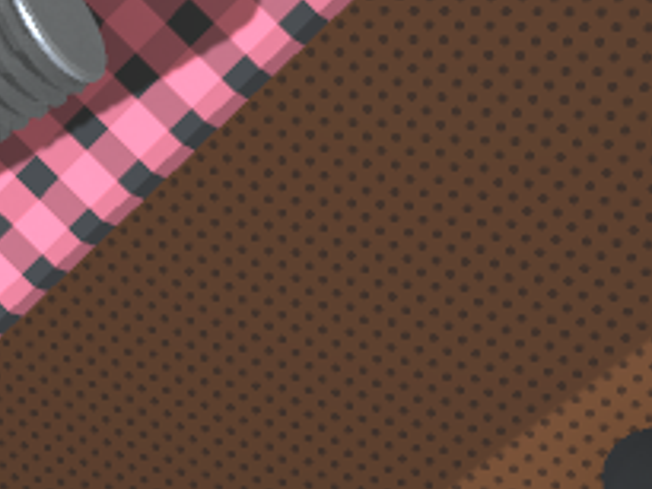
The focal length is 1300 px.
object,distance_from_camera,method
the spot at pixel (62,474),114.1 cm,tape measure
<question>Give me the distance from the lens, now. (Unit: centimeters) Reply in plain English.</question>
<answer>It's 114.1 cm.</answer>
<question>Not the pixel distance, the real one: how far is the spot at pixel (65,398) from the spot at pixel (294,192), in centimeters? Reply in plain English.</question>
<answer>I get 27.9 cm.</answer>
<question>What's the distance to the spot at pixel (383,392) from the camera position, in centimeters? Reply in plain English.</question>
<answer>The depth is 108 cm.</answer>
